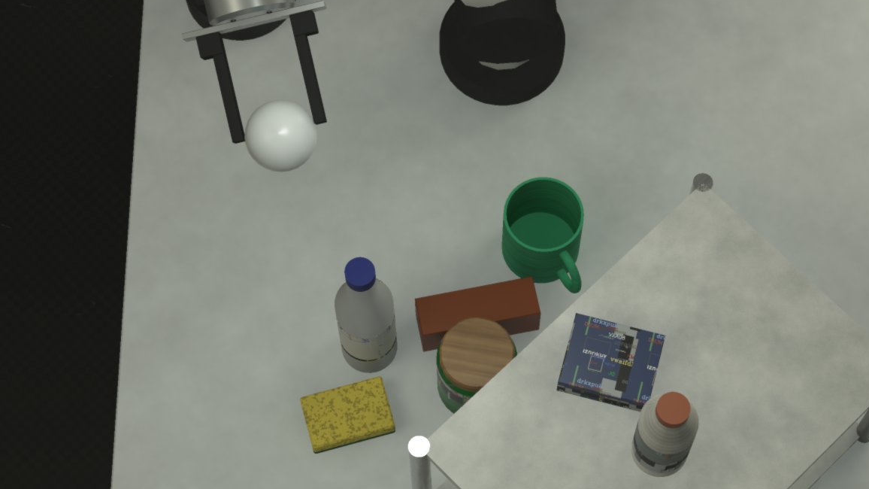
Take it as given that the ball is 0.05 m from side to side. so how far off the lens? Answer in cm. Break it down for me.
Physical size ≈ 5.0 cm (as stated)
Endpoints: (255, 161), (306, 110)
Size in the image = √((306 - 255)² + (161 - 110)²) = 72 px
Focal length ≈ 2050 px
Depth = focal length × physical size / size in the image = 2050 × 5.0 / 72 = 142.4 cm
